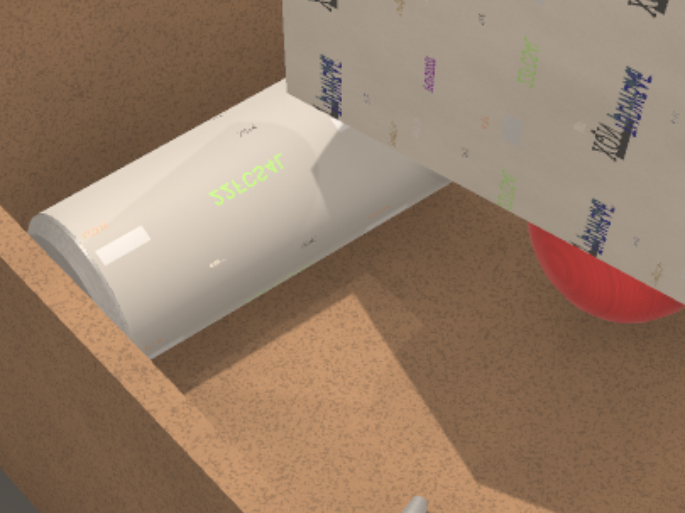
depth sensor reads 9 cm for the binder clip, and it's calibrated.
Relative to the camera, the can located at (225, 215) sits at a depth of 72 cm.
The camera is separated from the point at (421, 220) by 78 cm.
